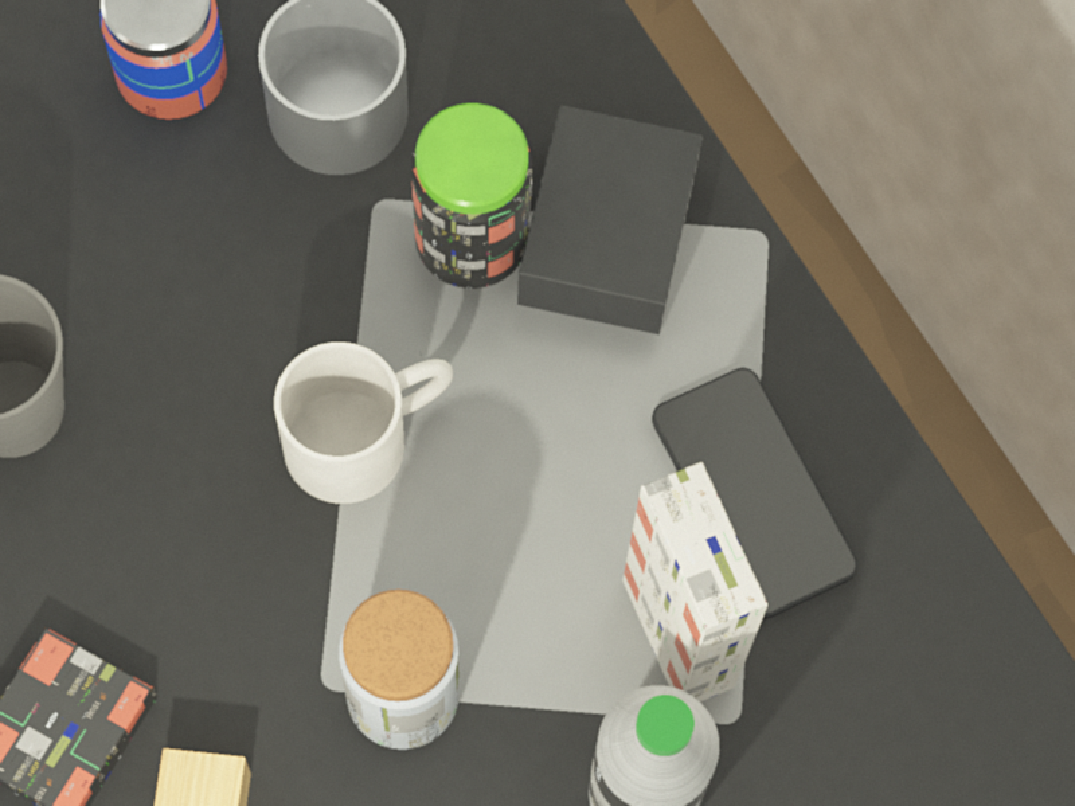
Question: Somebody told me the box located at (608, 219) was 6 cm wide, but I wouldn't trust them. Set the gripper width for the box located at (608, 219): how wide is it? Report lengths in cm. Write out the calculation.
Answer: Depth ~ 164.7 cm
Edge pixels: (537, 203), (680, 235)
Apparent span = sqrt((680 - 537)**2 + (235 - 203)**2) = 147 px
Focal length ~ 2740 px
Physical span = depth * apparent span / focal length = 164.7 * 147 / 2740 = 8.8 cm
